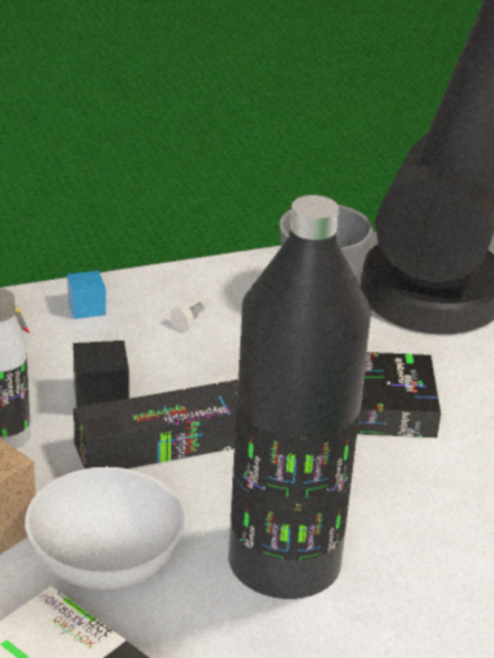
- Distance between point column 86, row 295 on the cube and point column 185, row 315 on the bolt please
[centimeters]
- ~10 centimetres
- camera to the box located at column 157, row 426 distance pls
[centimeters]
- ~116 centimetres
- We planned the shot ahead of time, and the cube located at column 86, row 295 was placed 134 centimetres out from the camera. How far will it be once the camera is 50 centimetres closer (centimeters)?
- 84 centimetres
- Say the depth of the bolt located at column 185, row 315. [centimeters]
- ~133 centimetres
